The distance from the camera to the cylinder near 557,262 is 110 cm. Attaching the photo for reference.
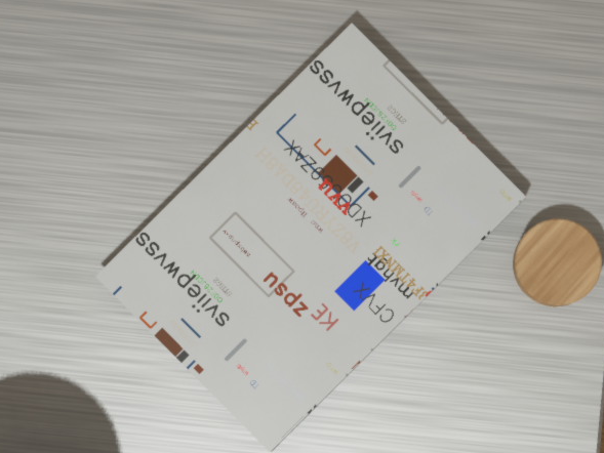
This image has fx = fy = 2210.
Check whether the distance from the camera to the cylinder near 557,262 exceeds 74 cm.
yes

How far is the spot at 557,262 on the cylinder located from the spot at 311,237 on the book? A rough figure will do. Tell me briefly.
Straight line: 12 cm.

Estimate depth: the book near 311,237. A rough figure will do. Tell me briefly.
111 cm.

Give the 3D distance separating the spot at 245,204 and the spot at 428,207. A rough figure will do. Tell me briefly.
Straight line: 9 cm.

